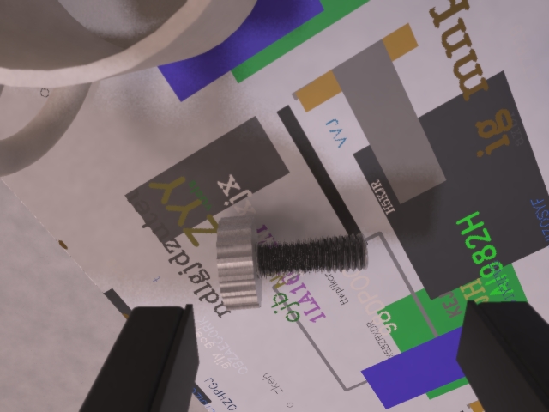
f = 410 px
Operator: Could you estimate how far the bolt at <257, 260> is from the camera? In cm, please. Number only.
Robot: 16.3
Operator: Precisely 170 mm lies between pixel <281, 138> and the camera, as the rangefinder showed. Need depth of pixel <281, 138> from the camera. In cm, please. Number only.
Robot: 17
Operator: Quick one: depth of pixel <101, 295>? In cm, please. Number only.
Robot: 115.2
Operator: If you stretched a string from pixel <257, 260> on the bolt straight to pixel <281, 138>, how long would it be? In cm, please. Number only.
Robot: 5.1
